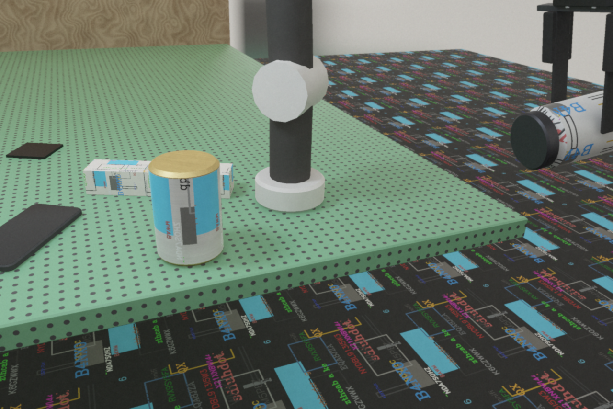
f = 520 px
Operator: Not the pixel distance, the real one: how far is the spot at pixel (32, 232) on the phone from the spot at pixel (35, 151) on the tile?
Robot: 30.5cm
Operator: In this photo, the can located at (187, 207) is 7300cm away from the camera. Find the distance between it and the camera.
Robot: Roughly 53.7cm. The 7300cm figure must have the wrong number or unit.
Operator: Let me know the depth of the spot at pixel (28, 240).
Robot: 59.6cm
